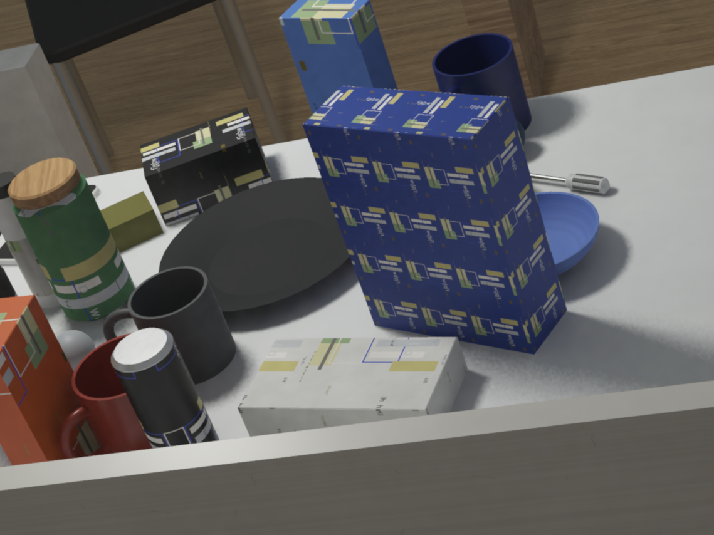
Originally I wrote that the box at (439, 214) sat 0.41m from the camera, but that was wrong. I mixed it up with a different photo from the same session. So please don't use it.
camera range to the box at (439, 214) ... 1.26m.
